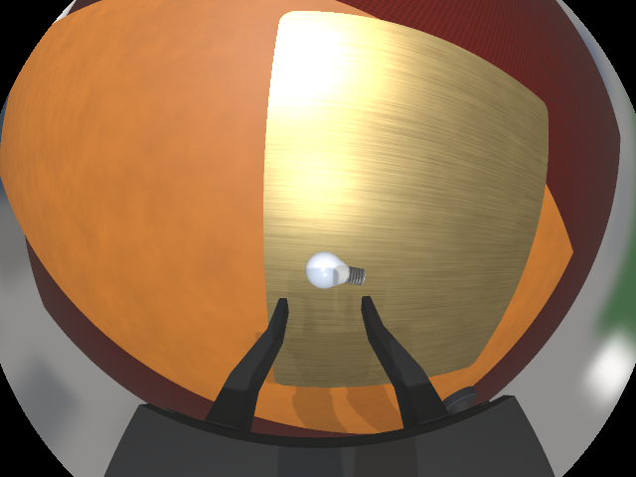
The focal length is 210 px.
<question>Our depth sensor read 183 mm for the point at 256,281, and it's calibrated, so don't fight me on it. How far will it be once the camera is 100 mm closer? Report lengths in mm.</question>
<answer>83</answer>
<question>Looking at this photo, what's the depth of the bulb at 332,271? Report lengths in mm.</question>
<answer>148</answer>
